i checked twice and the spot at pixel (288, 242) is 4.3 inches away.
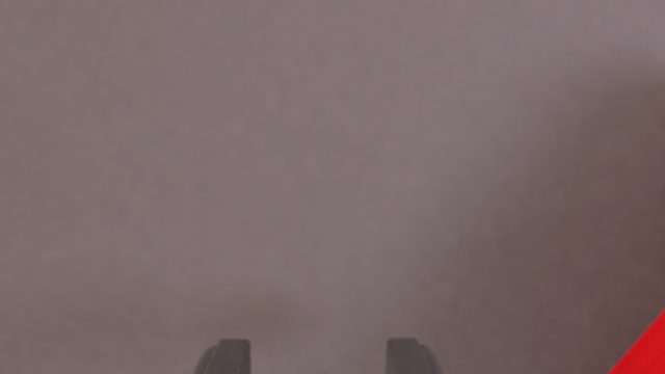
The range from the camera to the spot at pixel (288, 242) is 4.3 inches.
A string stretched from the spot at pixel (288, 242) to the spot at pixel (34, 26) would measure 5.2 inches.
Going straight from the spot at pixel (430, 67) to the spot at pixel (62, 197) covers 5.3 inches.
